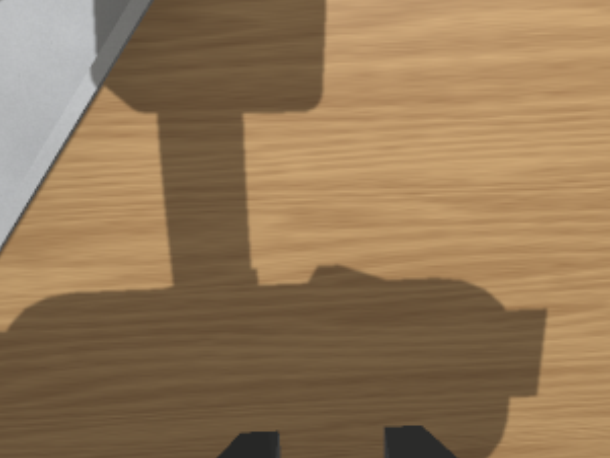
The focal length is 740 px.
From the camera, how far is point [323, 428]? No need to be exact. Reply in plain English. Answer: Point [323, 428] sits about 10 inches away.
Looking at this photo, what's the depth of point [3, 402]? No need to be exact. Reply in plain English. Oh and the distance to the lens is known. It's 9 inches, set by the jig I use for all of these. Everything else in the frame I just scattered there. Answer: Using the given value, 9 inches.
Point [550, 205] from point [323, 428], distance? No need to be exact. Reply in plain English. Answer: I get 4 inches.
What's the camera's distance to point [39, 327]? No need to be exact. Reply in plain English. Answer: Depth: 8 inches.
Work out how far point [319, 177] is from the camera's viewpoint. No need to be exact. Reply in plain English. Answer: 8 inches from the camera.
